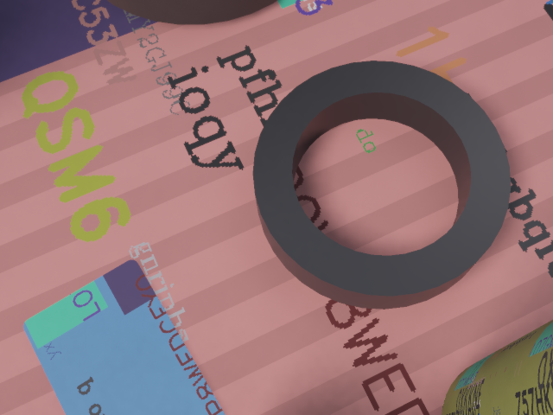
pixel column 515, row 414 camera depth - 6.5 inches
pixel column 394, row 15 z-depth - 13 inches
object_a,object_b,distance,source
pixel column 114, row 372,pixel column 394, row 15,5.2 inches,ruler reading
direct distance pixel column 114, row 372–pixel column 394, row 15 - 5.2 inches
